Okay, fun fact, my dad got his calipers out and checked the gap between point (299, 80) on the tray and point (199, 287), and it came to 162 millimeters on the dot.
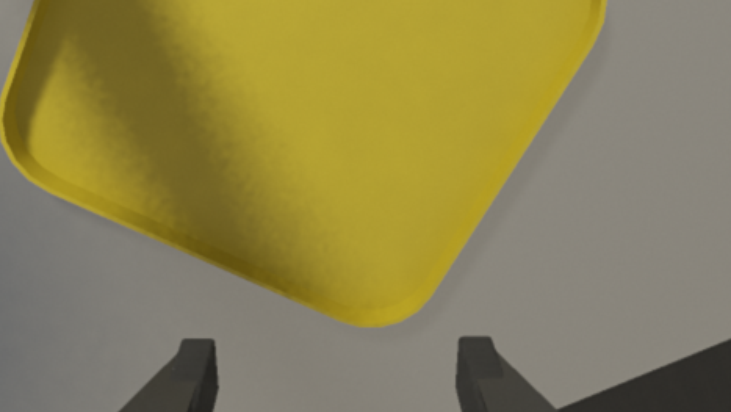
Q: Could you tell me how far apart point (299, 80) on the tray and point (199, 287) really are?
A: 162 millimeters
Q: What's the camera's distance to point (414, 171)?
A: 451 millimeters
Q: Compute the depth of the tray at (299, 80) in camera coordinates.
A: 426 millimeters
